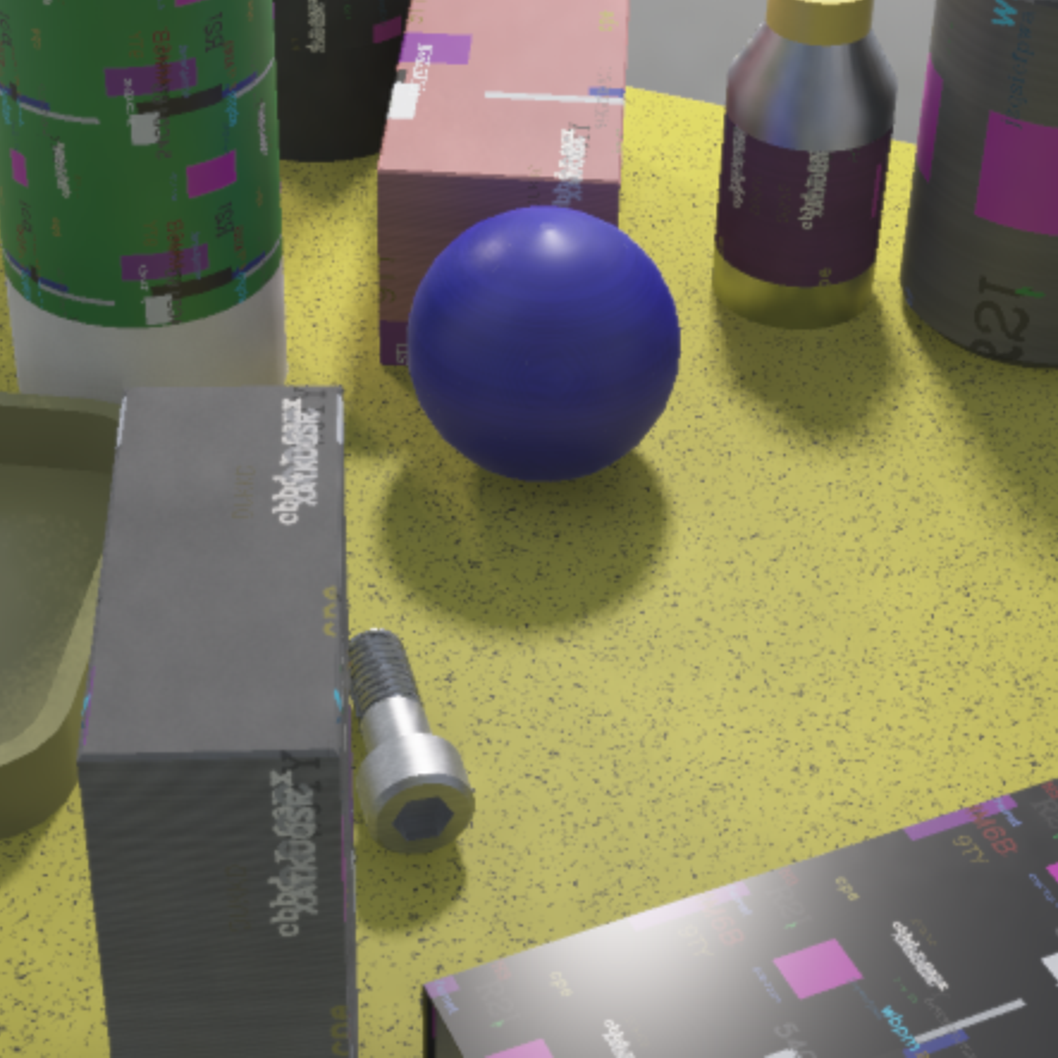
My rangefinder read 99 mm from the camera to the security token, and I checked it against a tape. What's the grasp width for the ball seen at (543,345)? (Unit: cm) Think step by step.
Distance from the camera ≈ 65.8 cm
Opposite edges: (407, 343), (679, 343)
Apparent span = 679 − 407 = 272 px
Focal length ≈ 2540 px
Real span = distance from the camera × apparent span / focal length = 65.8 × 272 / 2540 = 7.0 cm
